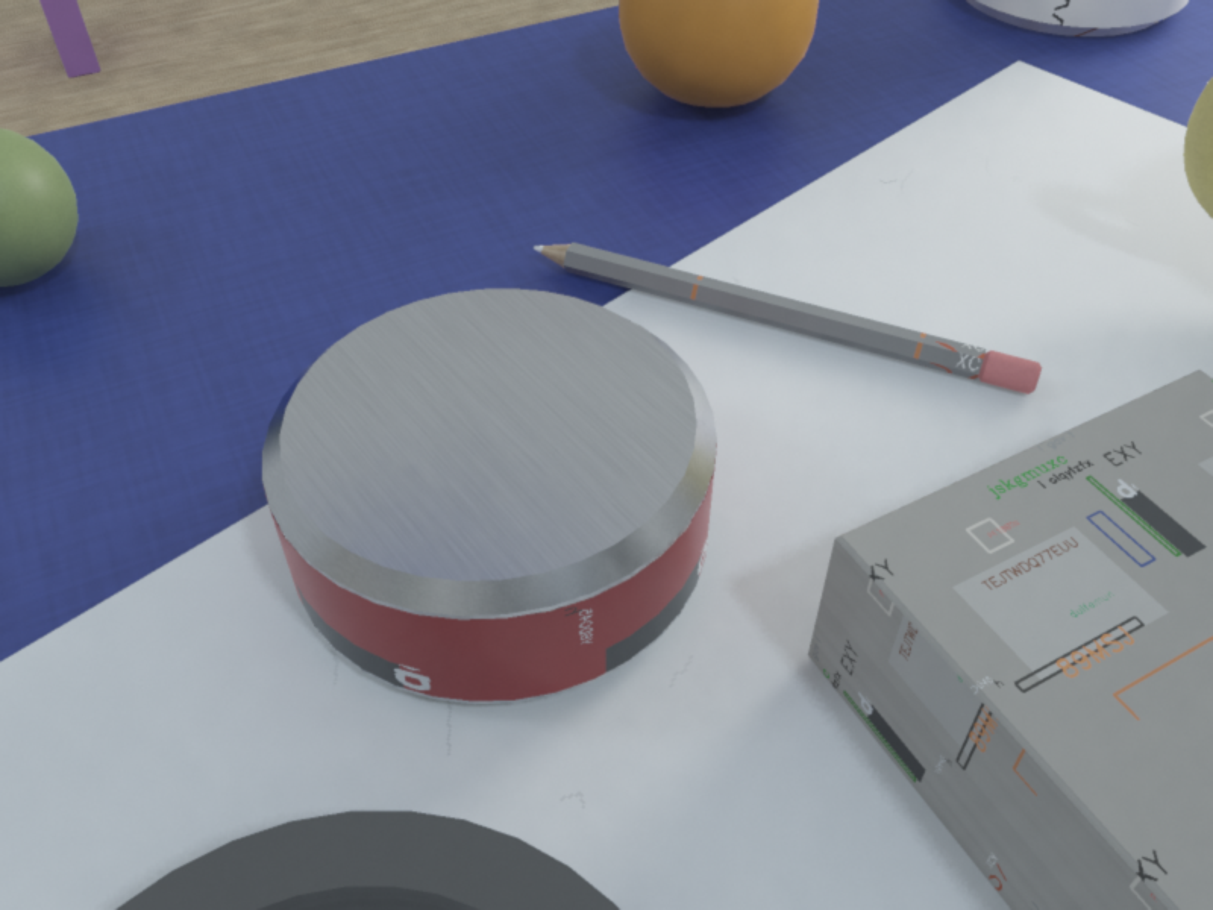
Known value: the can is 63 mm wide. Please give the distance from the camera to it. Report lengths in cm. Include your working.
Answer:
Actual size = 6.3 cm (as stated)
Endpoints: (267, 495), (711, 495)
Apparent size = 711 − 267 = 444 px
Focal length ≈ 1110 px
Distance = focal length × actual size / apparent size = 1110 × 6.3 / 444 = 15.8 cm
